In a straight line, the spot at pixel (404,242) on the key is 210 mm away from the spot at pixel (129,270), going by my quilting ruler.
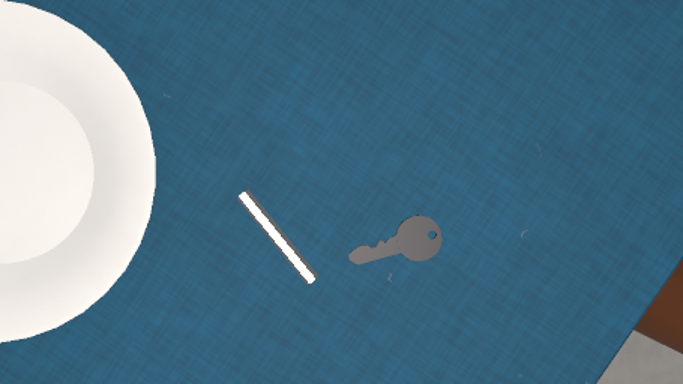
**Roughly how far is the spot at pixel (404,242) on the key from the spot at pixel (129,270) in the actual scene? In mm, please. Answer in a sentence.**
The 3D distance between the spot at pixel (404,242) on the key and the spot at pixel (129,270) comes to 210 mm.

